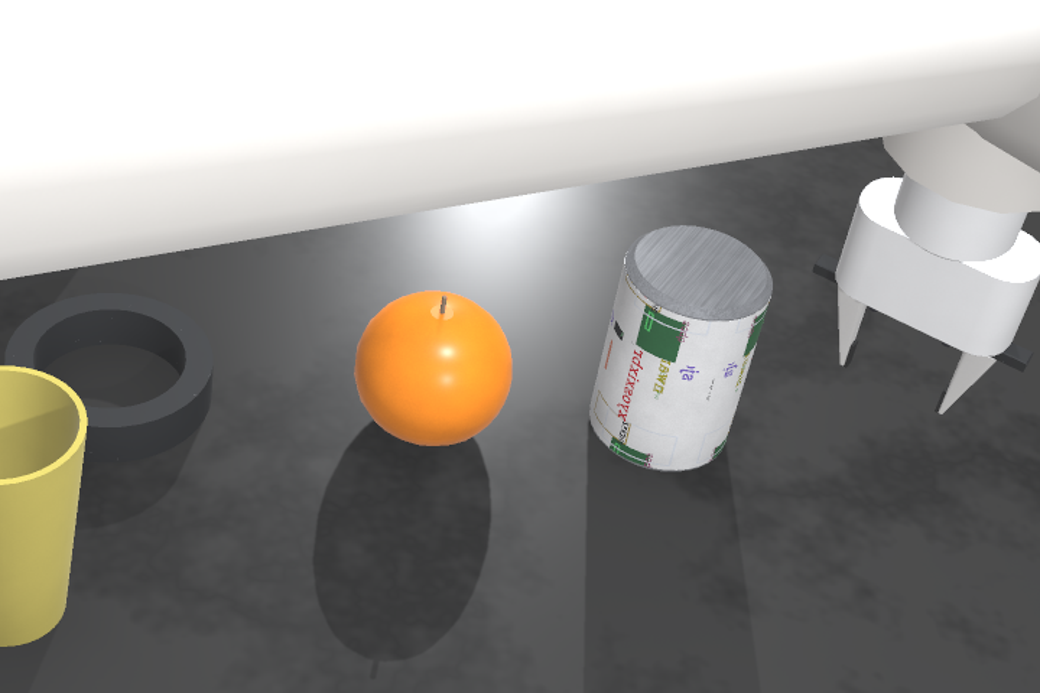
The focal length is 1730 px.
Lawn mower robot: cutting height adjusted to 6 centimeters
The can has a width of 7.2 centimeters.
